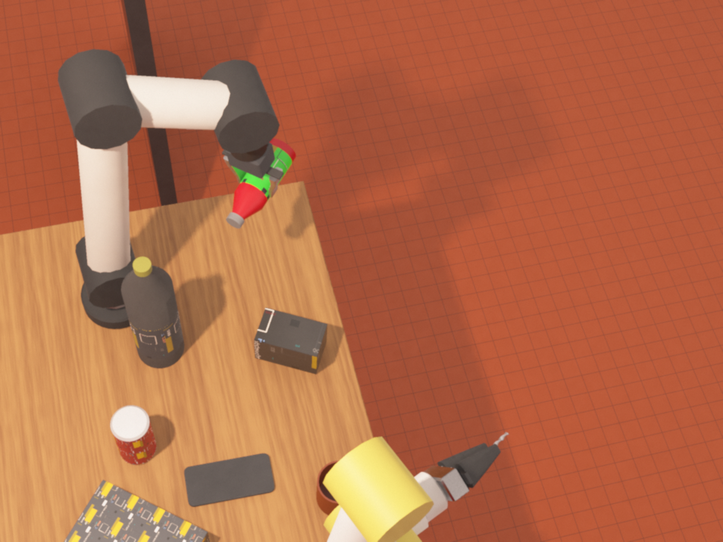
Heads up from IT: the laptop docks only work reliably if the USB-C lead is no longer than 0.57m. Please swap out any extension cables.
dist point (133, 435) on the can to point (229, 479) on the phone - 0.2m
